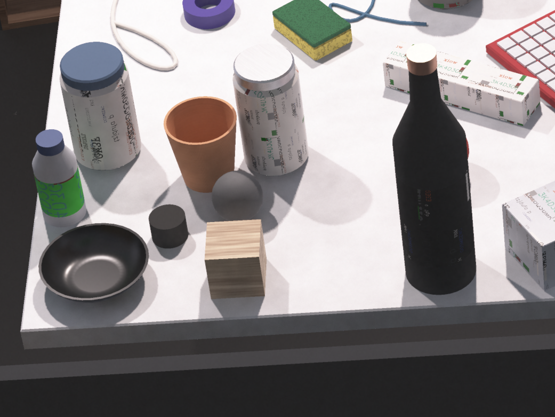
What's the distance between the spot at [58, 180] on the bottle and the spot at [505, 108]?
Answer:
The segment joining the spot at [58, 180] on the bottle and the spot at [505, 108] has a length of 0.51 m.
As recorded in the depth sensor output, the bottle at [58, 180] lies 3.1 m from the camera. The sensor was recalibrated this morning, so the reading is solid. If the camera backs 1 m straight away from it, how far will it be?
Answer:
That would be 4.1 m.
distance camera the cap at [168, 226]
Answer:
The cap at [168, 226] is at a depth of 3.09 m.
